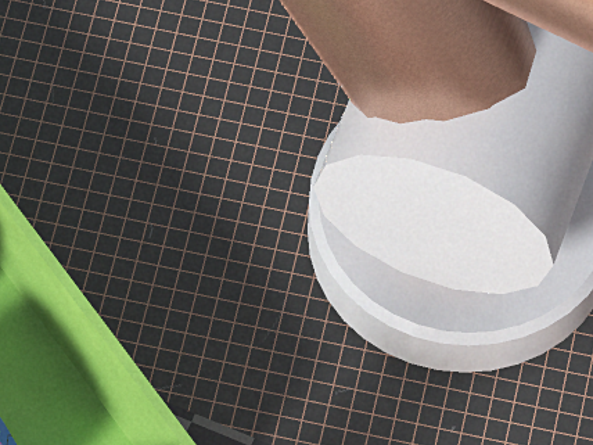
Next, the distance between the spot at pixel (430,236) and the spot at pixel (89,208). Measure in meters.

0.19

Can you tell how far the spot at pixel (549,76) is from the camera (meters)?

1.48

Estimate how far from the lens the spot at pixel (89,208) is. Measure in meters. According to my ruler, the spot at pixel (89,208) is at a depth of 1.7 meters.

1.7

